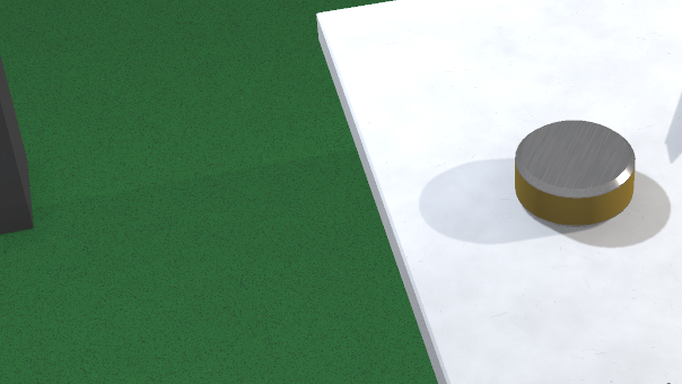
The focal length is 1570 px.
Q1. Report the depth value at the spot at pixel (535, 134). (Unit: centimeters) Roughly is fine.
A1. 112 centimetres

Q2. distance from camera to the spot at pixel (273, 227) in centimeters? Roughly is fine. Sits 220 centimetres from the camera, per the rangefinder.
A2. 220 centimetres

